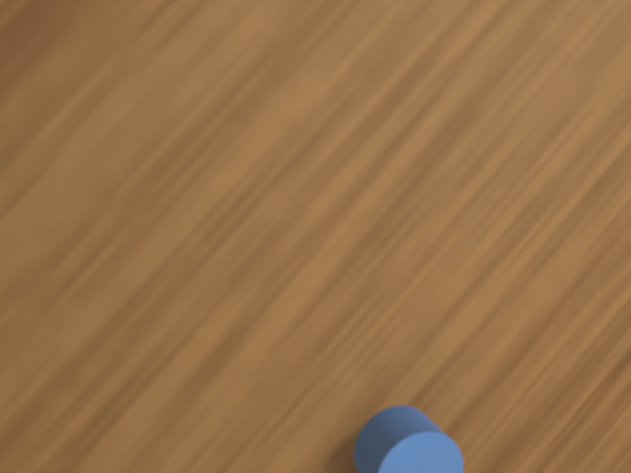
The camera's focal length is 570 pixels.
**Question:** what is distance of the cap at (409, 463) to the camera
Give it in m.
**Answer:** 0.166 metres.

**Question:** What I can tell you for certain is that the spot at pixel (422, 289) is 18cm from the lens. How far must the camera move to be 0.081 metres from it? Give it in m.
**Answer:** 0.099 metres.

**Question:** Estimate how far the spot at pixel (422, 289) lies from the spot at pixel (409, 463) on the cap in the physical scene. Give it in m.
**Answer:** 0.053 metres.

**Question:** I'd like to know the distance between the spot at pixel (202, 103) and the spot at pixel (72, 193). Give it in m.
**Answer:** 0.041 metres.

